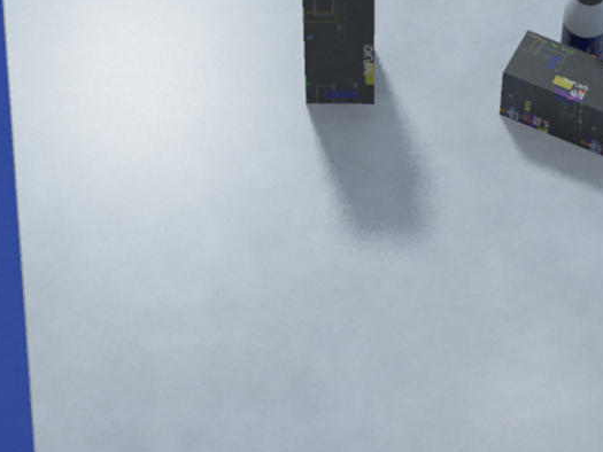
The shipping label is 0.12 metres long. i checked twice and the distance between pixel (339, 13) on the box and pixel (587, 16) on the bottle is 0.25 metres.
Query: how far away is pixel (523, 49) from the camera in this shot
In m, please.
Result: Relative to the camera, pixel (523, 49) sits at a depth of 2.46 metres.
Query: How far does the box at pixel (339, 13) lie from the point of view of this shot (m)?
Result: The distance from the camera to the box at pixel (339, 13) is 2.39 metres.
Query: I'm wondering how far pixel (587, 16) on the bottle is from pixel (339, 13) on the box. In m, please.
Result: Pixel (339, 13) on the box and pixel (587, 16) on the bottle are 0.25 metres apart.
